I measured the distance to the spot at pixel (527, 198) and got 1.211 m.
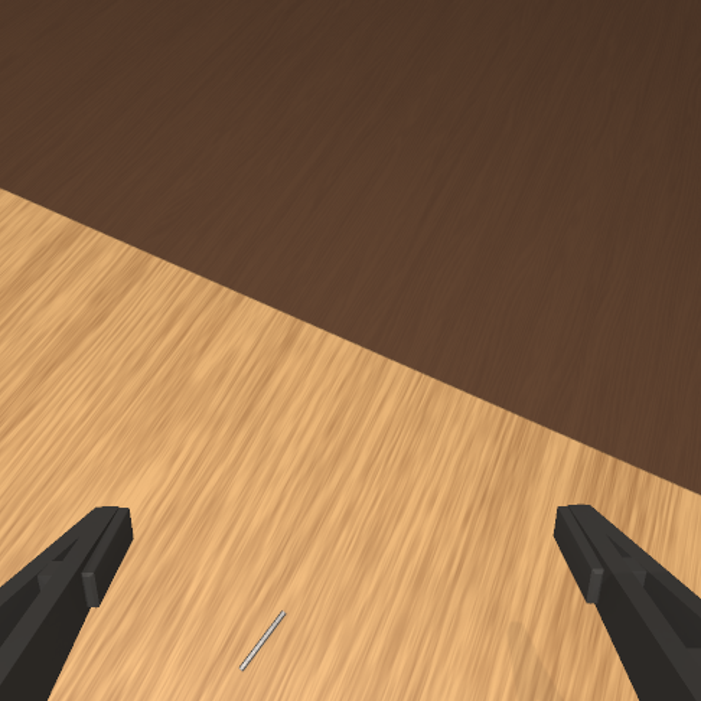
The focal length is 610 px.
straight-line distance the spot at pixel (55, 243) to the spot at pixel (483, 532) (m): 0.295
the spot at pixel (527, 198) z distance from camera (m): 1.211
